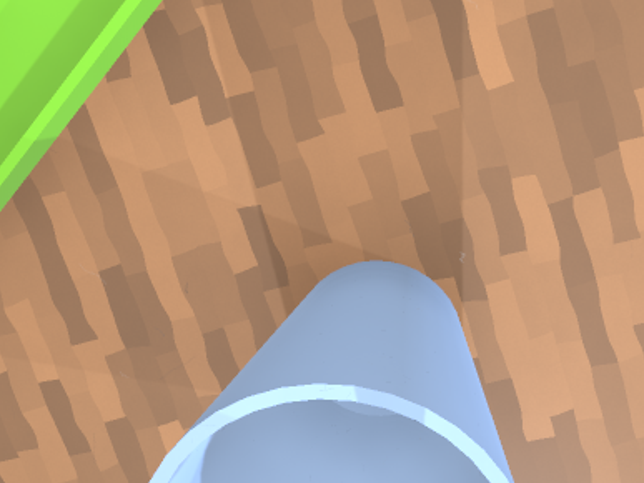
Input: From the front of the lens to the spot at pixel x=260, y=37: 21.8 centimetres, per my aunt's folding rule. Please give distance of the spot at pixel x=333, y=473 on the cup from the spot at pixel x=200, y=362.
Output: I get 5.5 centimetres.
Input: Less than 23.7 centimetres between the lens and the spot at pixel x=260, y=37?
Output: yes
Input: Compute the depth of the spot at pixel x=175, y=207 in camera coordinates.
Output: 23.5 centimetres from the camera.
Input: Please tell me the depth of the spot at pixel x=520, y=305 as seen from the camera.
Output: 22.8 centimetres from the camera.
